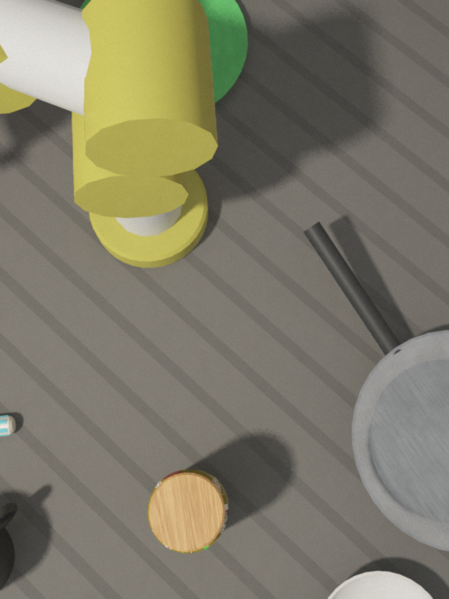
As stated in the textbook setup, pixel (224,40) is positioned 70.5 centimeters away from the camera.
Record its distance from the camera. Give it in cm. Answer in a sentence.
The distance between the lens and pixel (224,40) is 70.5 cm.
